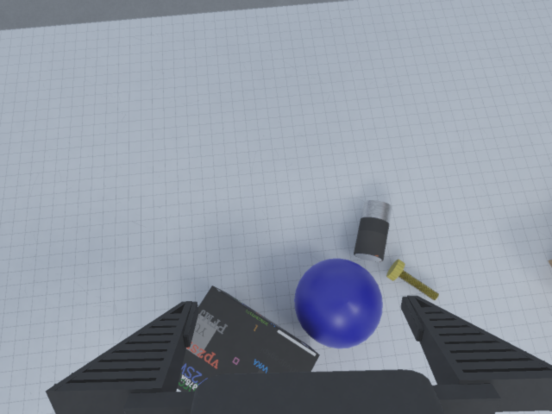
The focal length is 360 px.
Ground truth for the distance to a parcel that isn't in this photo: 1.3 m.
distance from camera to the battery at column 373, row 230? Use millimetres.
308 mm
